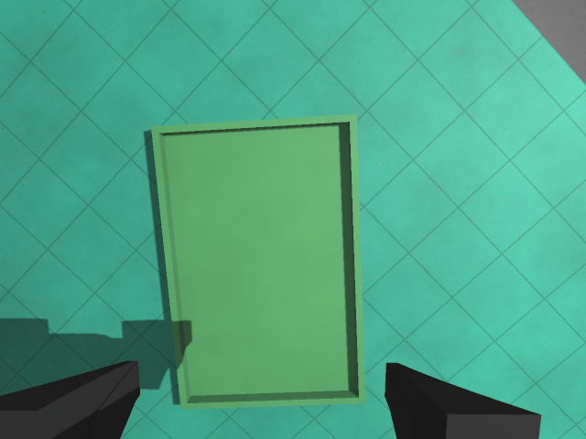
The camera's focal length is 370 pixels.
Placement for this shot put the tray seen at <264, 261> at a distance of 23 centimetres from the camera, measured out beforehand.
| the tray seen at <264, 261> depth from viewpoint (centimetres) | 23 |
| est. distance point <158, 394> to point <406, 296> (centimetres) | 17.6 |
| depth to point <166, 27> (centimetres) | 21.5 |
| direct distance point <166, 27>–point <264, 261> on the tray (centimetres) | 14.9 |
